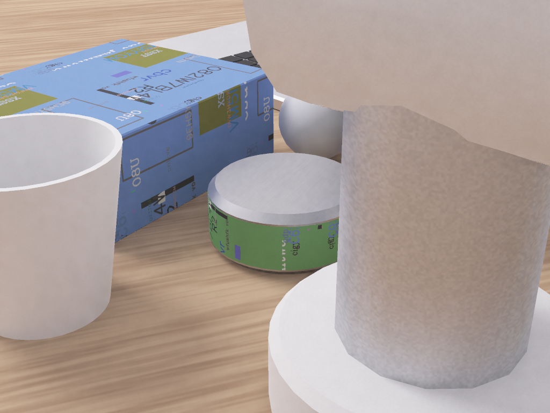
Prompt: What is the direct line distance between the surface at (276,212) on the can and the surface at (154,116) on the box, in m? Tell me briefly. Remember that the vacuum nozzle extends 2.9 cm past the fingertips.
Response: roughly 0.099 meters

